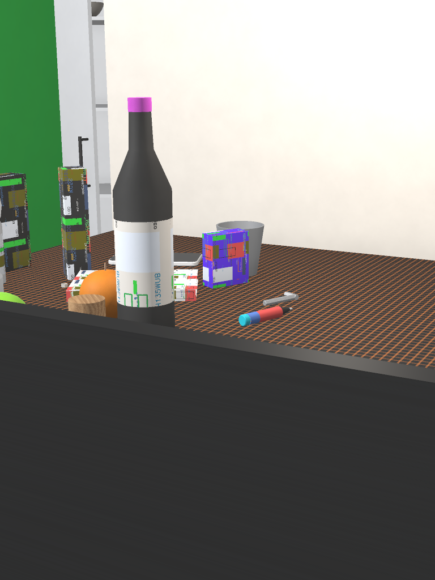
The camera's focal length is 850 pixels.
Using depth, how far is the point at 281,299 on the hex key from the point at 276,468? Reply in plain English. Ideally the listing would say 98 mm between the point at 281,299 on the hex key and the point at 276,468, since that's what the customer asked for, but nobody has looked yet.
My estimate is 780 mm.
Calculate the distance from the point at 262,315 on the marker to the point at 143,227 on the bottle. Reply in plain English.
approx 210 mm
